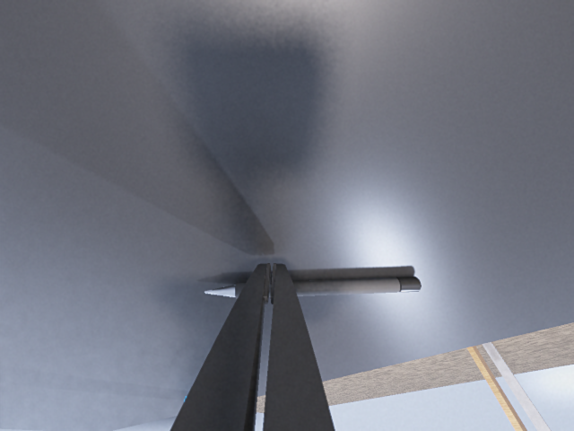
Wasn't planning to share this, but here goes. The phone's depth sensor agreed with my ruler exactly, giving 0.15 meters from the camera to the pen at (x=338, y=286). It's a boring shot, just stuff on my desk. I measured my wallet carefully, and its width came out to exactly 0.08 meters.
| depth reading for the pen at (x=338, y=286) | 0.15 meters |
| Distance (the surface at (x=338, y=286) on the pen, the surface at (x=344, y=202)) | 0.07 meters |
